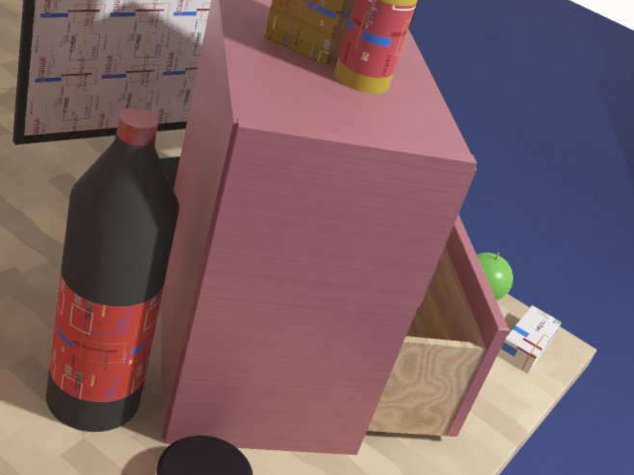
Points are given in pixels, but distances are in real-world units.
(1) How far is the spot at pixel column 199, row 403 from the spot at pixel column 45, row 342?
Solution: 0.195 m
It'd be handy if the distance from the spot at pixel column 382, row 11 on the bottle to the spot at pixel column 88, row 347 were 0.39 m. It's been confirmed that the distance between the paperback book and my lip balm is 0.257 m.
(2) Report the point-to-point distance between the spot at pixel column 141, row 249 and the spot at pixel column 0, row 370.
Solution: 0.249 m
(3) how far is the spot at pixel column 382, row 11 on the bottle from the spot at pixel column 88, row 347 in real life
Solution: 0.375 m
